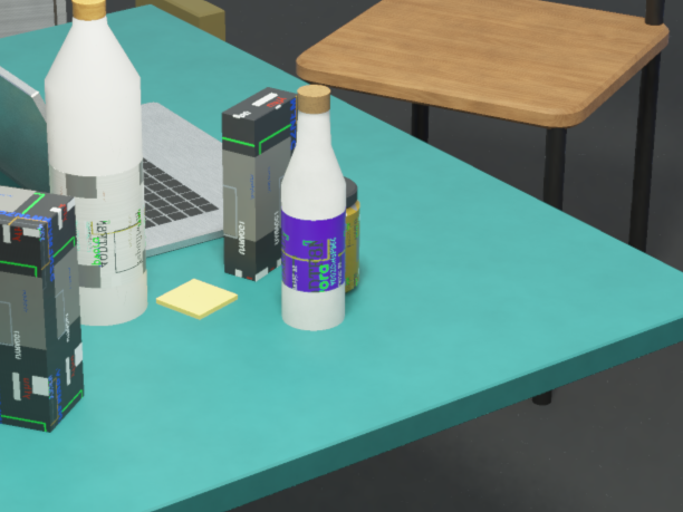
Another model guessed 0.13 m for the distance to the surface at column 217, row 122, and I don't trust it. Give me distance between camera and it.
2.59 m
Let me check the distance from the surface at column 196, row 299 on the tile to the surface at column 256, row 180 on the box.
0.13 m
